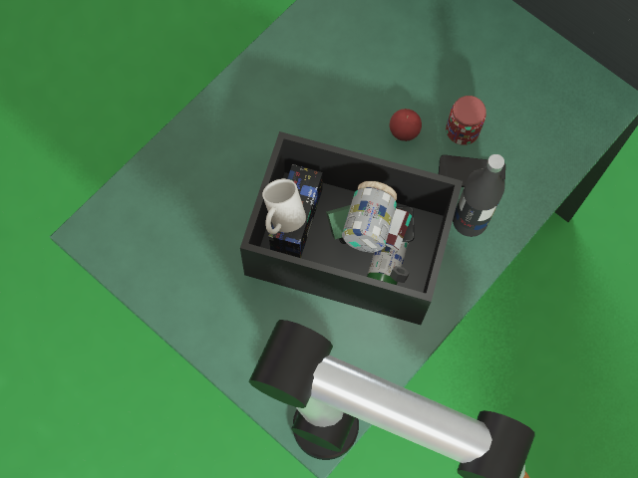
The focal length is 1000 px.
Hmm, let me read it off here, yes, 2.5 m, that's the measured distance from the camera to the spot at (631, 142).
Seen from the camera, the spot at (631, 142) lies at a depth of 2.5 m.
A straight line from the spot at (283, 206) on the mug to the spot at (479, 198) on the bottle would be 0.3 m long.
